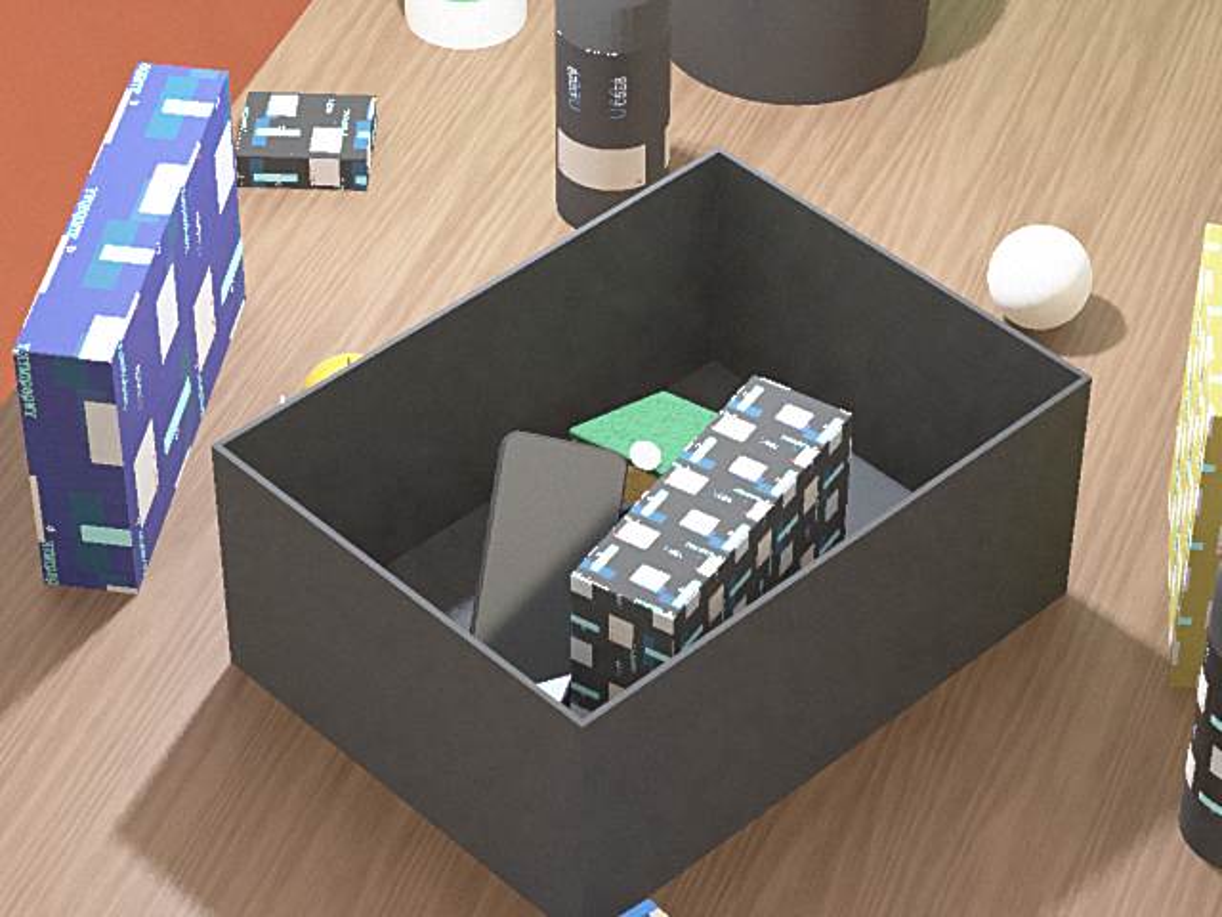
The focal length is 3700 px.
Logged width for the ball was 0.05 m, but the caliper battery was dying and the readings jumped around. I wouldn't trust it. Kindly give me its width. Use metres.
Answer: ~0.06 m
